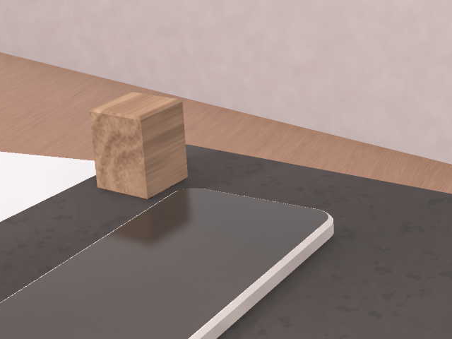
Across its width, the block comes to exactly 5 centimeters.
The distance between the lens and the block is 53 centimeters.
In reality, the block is 5 centimeters wide.
